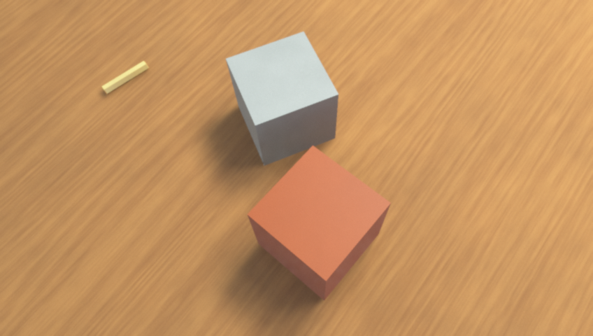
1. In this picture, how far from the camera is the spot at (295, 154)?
315 mm
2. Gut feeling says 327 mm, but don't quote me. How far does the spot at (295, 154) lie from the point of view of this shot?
315 mm
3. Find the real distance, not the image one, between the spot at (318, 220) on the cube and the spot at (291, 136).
73 mm
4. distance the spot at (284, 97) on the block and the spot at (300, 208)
70 mm
